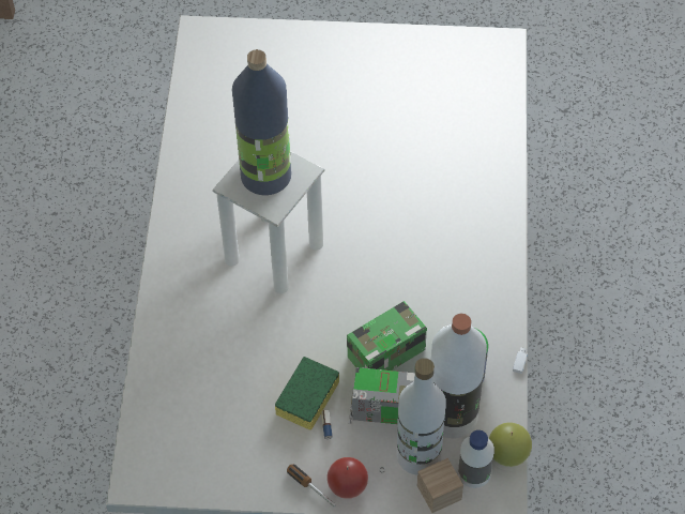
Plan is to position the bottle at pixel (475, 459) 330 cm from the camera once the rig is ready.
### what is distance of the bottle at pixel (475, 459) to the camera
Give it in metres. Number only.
2.68

